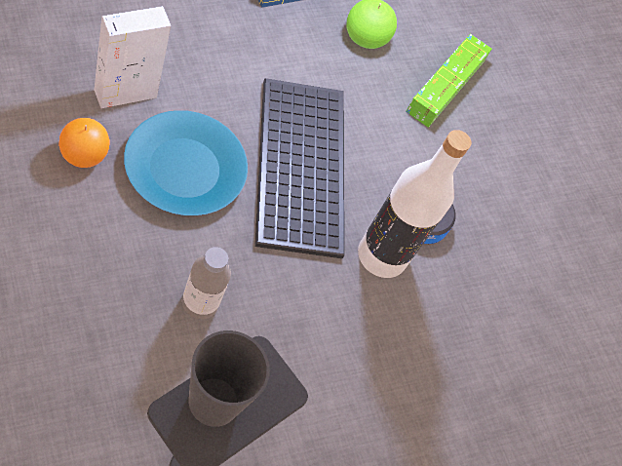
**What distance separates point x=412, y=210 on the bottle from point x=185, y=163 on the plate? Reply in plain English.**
About 0.36 m apart.

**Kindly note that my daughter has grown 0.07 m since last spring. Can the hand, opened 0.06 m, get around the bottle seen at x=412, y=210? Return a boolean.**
false

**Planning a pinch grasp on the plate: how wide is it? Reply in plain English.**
roughly 0.18 m

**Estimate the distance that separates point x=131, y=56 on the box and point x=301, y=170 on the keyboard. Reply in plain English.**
Straight line: 0.31 m.

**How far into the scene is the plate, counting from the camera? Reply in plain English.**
About 1.46 m.

